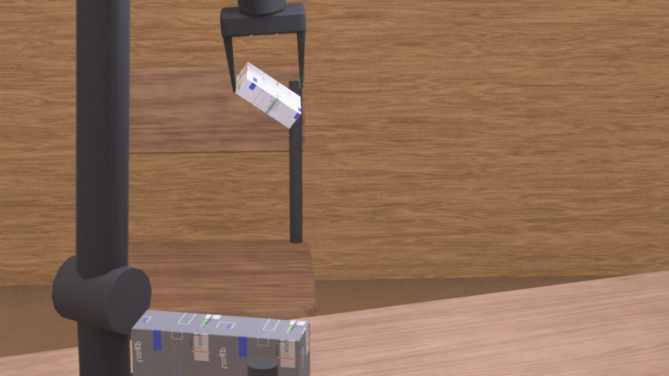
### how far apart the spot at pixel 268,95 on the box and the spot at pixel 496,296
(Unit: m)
0.5 m

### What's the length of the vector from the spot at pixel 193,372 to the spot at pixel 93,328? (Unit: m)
0.19 m

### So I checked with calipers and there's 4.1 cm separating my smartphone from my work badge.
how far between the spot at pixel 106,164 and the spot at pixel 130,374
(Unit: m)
0.28 m

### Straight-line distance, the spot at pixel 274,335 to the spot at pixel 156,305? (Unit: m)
1.44 m

